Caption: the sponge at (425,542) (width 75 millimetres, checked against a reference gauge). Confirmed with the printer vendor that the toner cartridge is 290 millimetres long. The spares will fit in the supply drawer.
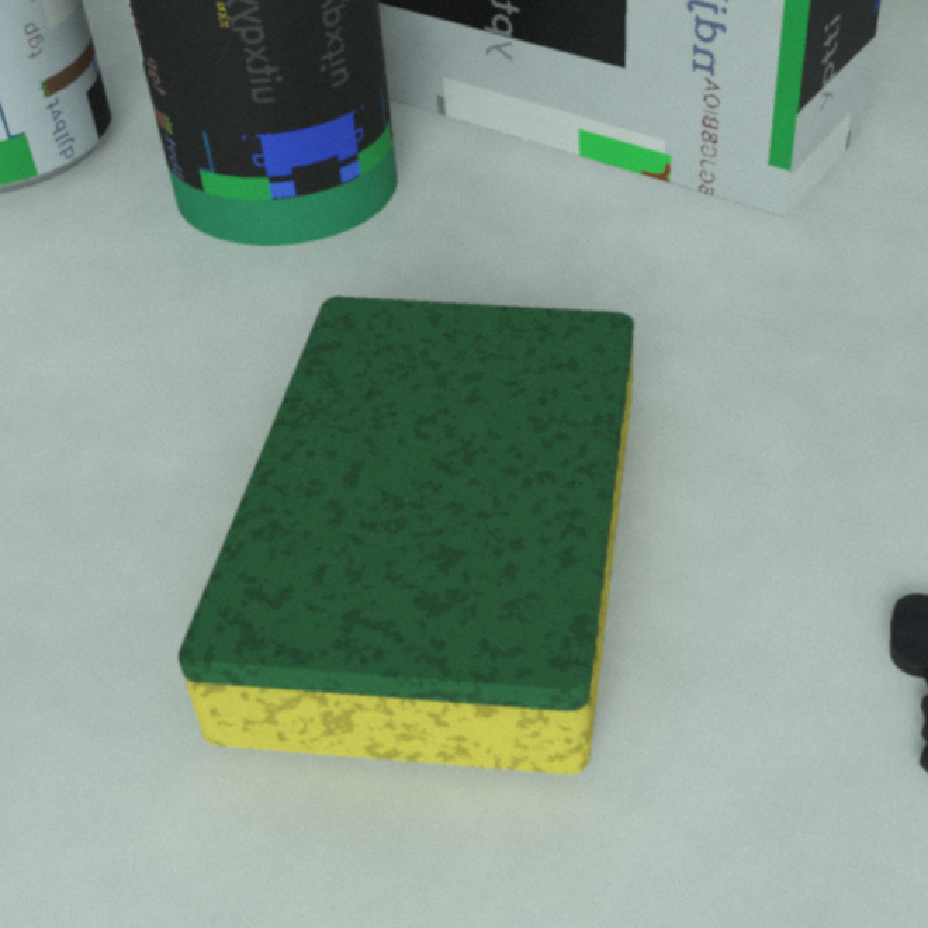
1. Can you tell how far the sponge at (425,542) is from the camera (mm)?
263
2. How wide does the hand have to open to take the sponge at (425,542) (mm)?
75
